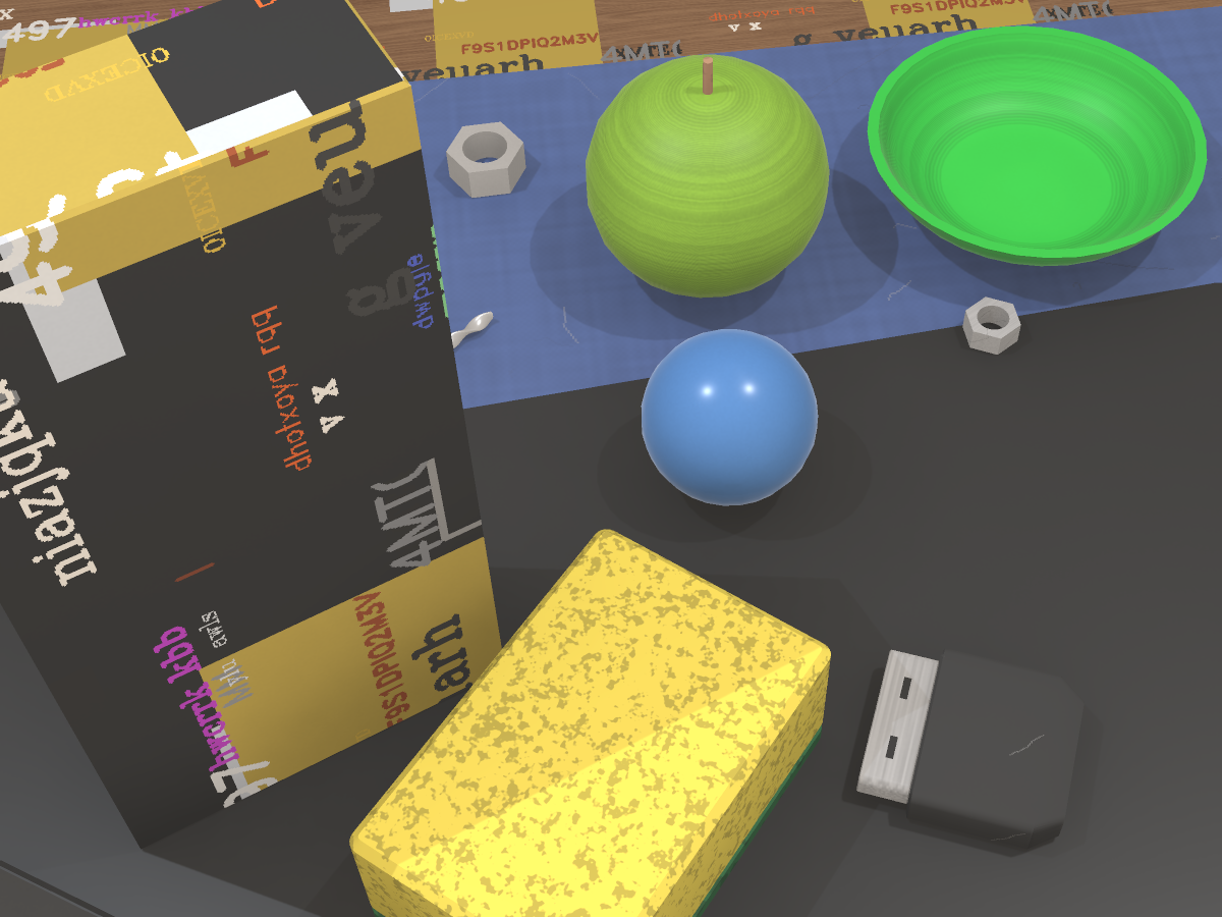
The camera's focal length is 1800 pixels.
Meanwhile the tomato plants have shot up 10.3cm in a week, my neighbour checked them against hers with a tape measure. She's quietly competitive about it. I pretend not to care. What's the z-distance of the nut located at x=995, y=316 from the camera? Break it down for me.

Real size ≈ 1.4 cm
Endpoints: (964, 319), (1019, 332)
Size in the image = √((1019 - 964)² + (332 - 319)²) = 57 px
Distance = focal length · real size / size in the image = 1800 · 1.4 / 57 = 44.2 cm
